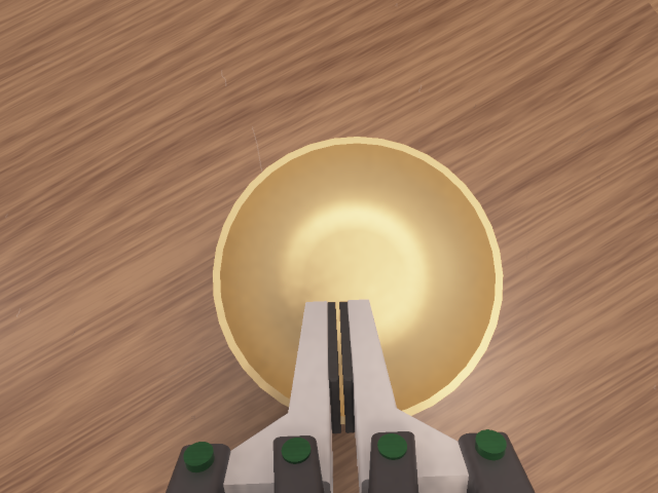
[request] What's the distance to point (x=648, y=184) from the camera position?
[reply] 233 mm
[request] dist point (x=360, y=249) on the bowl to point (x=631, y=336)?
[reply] 129 mm
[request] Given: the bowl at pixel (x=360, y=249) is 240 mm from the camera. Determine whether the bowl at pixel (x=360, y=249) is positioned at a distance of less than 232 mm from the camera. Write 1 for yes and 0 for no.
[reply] 0
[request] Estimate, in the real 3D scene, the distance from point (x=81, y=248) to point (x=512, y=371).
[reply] 222 mm
